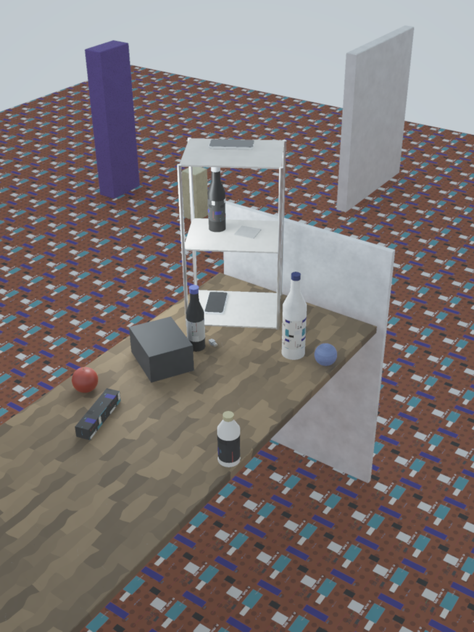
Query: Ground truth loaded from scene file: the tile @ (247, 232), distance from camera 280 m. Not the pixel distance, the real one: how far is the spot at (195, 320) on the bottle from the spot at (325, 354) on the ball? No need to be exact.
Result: 43 cm.
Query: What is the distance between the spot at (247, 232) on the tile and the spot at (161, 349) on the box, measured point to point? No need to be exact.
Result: 53 cm.
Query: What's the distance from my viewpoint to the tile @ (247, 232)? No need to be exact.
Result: That 280 m doesn't fit this picture. I'd estimate 280 cm.
